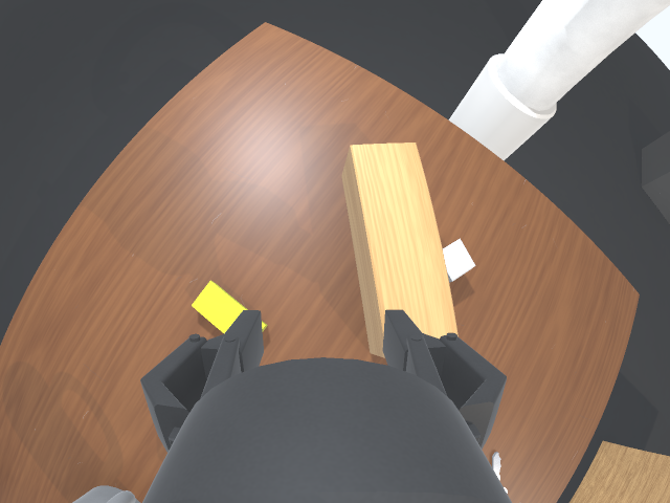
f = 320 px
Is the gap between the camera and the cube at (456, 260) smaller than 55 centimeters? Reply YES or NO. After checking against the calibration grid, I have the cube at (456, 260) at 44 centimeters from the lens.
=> YES.
